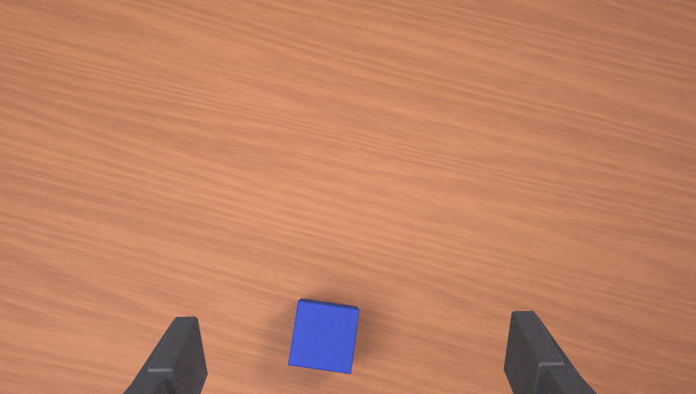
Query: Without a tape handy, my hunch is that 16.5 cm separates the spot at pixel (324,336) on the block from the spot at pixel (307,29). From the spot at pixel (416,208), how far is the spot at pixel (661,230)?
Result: 14.5 cm
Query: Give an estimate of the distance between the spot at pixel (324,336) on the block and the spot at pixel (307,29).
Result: 18.2 cm
